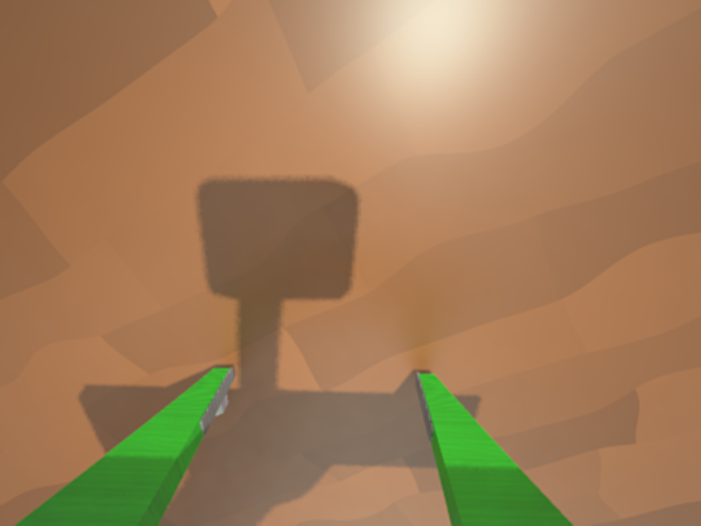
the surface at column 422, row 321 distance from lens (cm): 10
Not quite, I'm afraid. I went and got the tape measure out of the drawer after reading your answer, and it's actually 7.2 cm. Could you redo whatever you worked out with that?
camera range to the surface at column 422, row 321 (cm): 7.2
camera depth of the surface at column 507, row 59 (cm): 5
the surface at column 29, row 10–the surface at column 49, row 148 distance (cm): 2.3
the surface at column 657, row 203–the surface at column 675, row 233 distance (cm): 0.9
